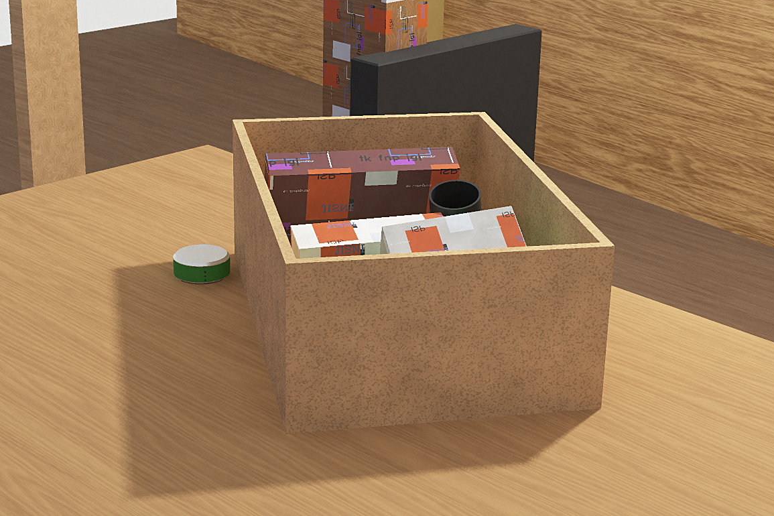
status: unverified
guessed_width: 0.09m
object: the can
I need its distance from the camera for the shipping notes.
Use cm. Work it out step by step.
Real span: about 8.2 cm
Endpoints: (173, 264), (229, 264)
Span in pixels = 229 - 173 = 56 px
Focal length: about 1430 px
Distance from the camera = focal length * real span / span in pixels = 1430 * 8.2 / 56 = 209.4 cm
